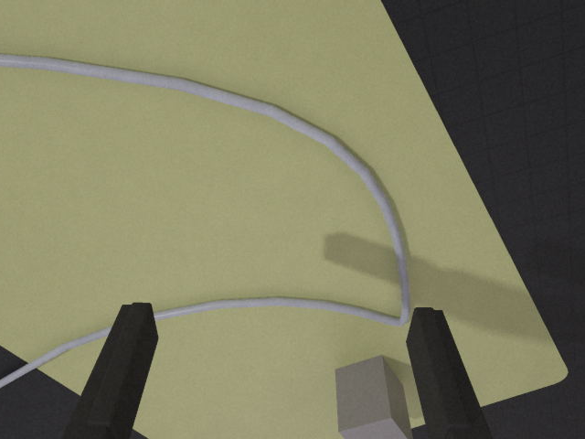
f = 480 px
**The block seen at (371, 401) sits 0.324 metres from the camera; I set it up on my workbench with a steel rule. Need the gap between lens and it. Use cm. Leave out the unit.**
32.4

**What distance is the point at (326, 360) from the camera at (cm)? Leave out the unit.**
35.4

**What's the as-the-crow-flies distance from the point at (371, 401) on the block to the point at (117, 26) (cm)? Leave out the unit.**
27.2

